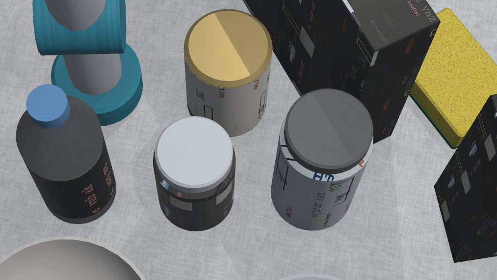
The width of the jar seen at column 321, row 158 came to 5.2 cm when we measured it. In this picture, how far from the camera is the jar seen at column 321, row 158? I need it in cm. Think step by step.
Actual size = 5.2 cm (from the question)
Edges: (278, 142), (361, 176)
Size in the image = √((361 - 278)² + (176 - 142)²) = 90 px
Focal length ≈ 940 px
Distance from the camera = focal length · actual size / size in the image = 940 · 5.2 / 90 = 54.3 cm
